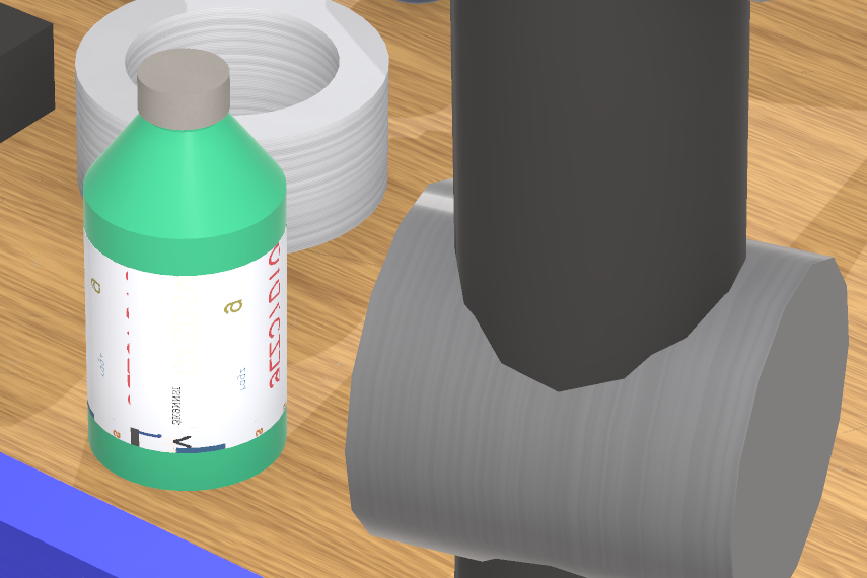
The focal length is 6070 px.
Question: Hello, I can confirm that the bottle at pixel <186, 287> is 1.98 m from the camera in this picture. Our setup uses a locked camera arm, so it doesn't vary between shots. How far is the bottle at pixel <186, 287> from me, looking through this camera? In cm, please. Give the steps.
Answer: Distance from the camera = 198.0 cm (from the question)
Answer: 198.0 cm
